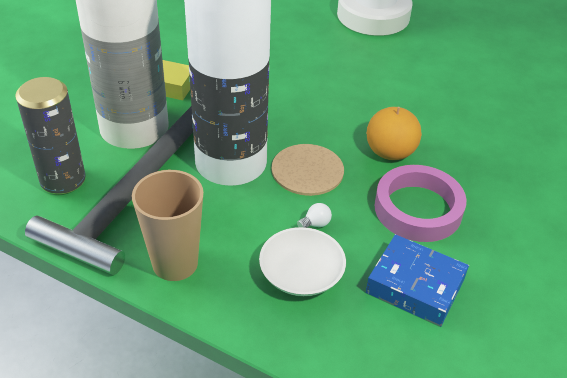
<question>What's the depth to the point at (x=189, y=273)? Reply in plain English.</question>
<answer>Approximately 29.9 inches.</answer>
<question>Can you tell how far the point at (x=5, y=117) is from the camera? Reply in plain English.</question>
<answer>Looks like 37 inches.</answer>
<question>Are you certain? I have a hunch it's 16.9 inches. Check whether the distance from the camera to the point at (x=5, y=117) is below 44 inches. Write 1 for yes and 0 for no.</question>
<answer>1</answer>
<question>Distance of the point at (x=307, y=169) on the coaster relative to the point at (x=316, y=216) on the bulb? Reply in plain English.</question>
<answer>Just about 3.8 inches.</answer>
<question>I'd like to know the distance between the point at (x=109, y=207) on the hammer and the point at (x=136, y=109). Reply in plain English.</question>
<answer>5.3 inches or so.</answer>
